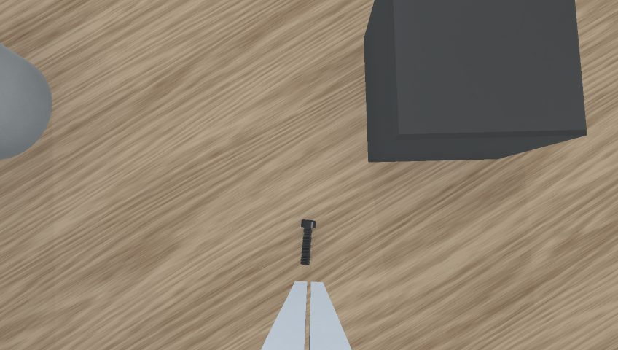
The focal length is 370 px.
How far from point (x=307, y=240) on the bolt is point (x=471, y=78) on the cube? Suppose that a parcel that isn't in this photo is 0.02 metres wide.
0.086 metres
